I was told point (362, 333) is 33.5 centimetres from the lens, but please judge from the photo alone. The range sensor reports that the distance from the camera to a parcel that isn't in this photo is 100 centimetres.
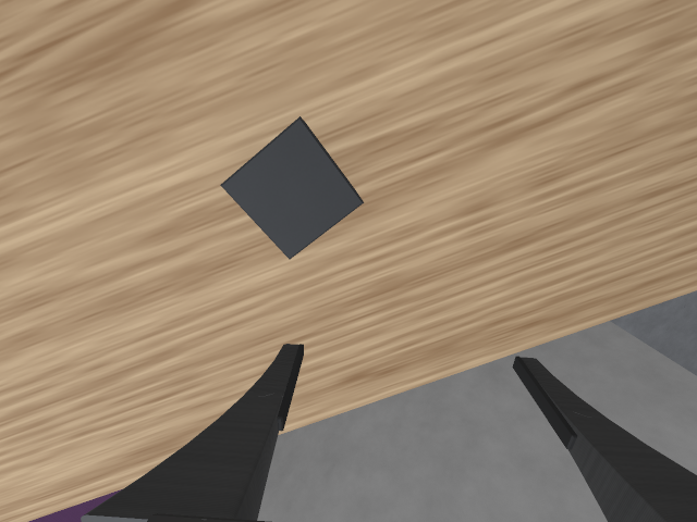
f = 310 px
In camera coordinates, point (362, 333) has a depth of 20.2 centimetres.
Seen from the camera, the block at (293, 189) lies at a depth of 12.3 centimetres.
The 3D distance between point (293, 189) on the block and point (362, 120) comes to 5.9 centimetres.
